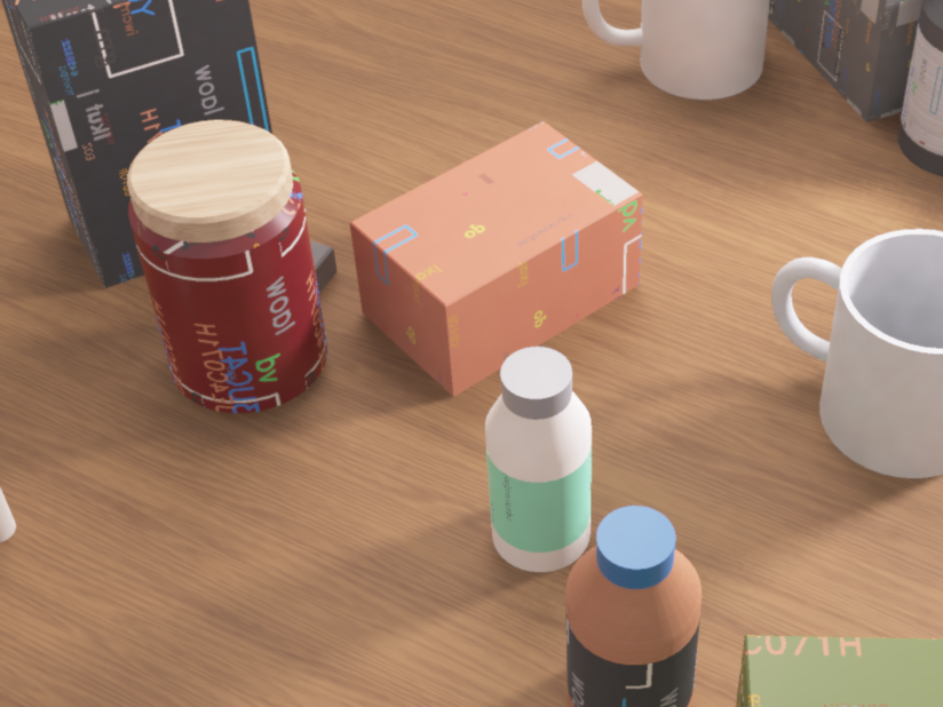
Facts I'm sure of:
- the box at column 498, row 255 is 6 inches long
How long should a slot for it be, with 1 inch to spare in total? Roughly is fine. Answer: 7 inches
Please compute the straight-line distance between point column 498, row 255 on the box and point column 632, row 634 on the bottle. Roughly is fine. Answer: 10 inches
